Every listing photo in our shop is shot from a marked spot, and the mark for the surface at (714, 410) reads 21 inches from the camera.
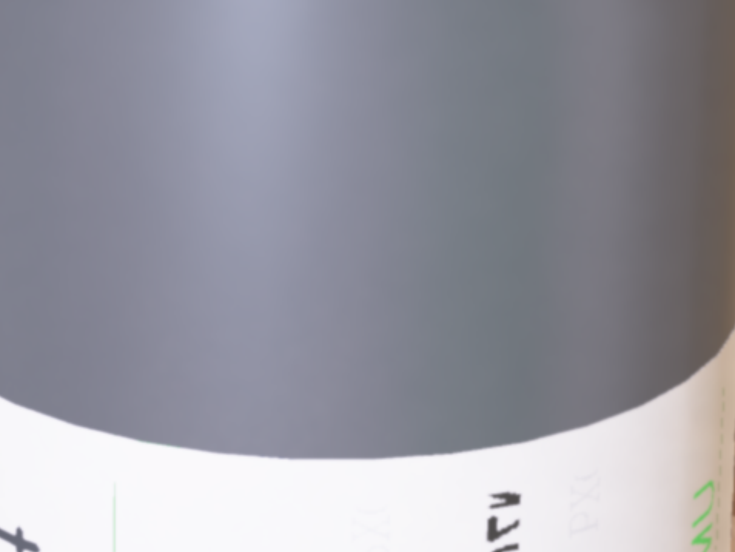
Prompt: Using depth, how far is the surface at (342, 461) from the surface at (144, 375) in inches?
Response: approximately 0.7 inches

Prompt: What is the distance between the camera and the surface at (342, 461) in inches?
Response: approximately 20.1 inches

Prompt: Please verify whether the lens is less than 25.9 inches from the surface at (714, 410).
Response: yep

